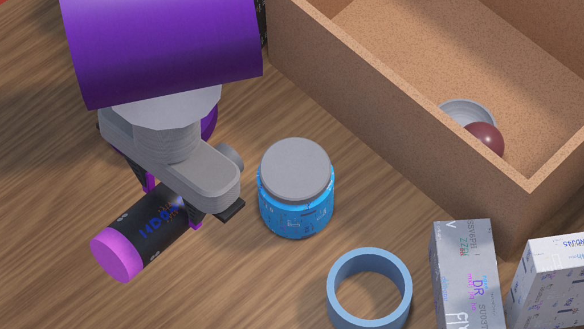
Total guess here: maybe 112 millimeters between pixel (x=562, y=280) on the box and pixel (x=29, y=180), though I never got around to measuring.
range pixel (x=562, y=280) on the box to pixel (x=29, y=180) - 622 millimeters
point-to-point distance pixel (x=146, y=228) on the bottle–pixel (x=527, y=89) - 667 millimeters
